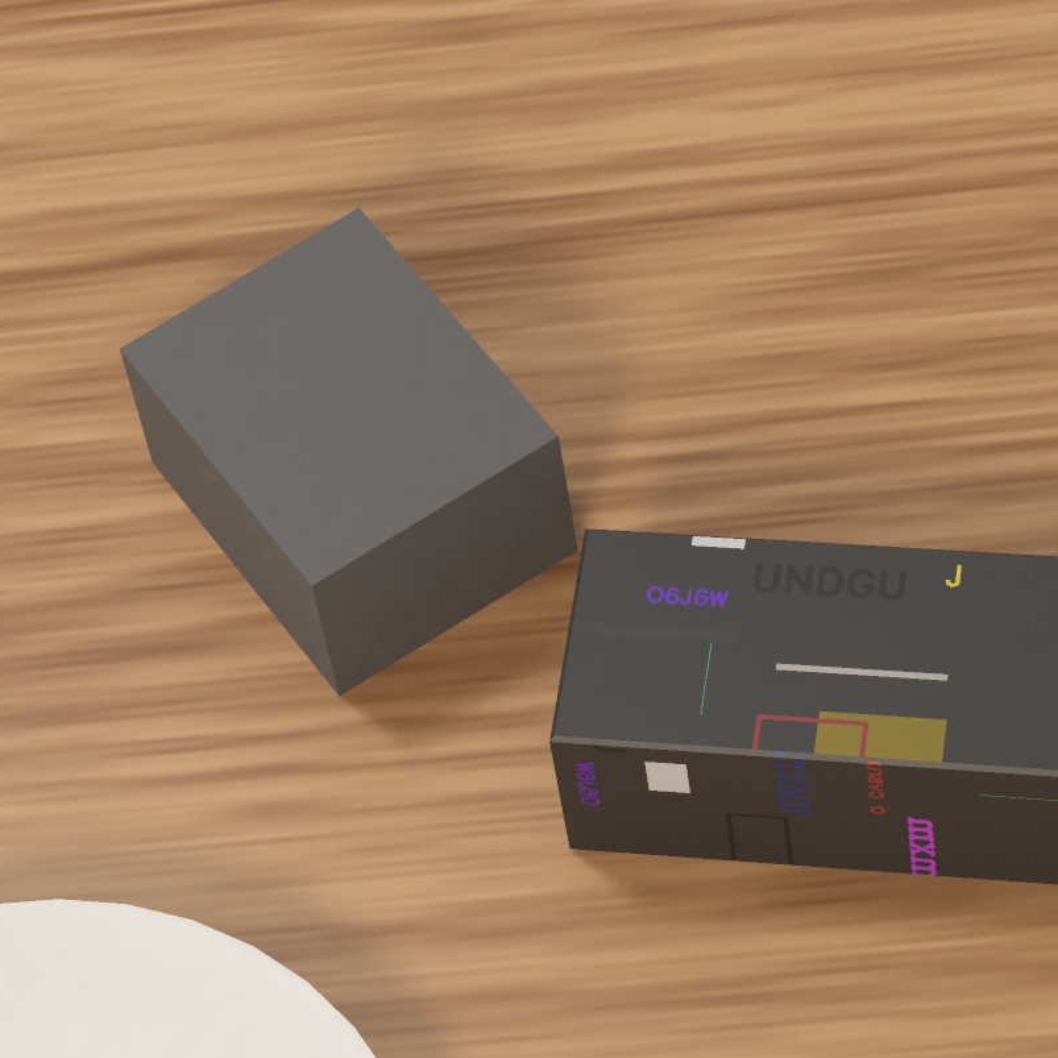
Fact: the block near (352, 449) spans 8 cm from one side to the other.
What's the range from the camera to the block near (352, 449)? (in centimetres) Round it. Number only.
113
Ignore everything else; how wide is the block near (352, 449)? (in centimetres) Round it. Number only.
8
